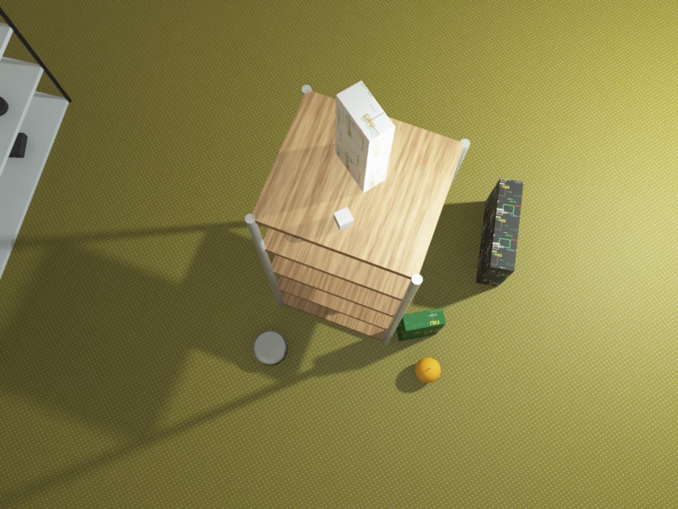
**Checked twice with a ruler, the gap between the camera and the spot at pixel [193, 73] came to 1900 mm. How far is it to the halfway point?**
950 mm

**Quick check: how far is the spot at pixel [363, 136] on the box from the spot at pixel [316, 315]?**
854 mm

